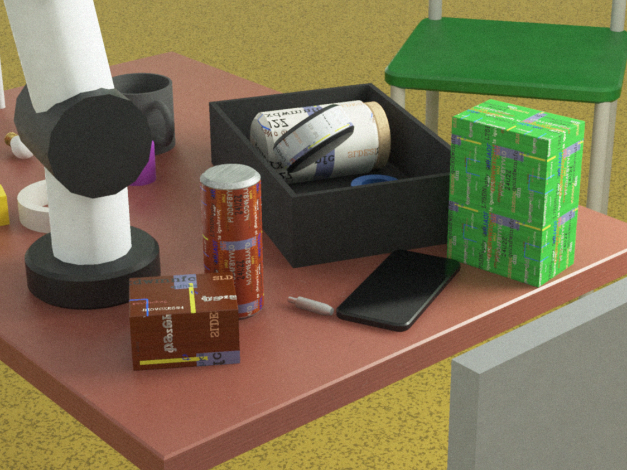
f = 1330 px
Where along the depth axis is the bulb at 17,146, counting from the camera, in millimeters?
It's about 1552 millimetres away.

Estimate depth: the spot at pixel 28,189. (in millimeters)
Around 1420 millimetres.

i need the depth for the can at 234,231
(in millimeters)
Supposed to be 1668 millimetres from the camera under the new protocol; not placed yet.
Maybe 1158 millimetres.

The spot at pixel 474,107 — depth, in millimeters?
1273 millimetres or so.

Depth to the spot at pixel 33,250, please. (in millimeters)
Somewhere near 1255 millimetres.

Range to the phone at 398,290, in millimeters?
Depth: 1231 millimetres.

